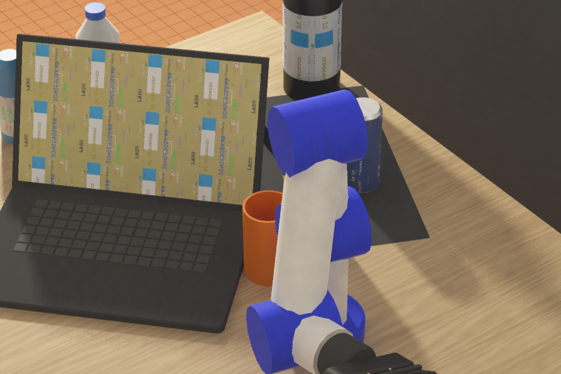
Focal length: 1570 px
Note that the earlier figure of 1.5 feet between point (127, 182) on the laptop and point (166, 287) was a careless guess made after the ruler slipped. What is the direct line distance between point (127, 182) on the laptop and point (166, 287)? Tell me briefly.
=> About 0.7 feet apart.
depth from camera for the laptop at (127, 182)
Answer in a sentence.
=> It's 7.2 feet away.
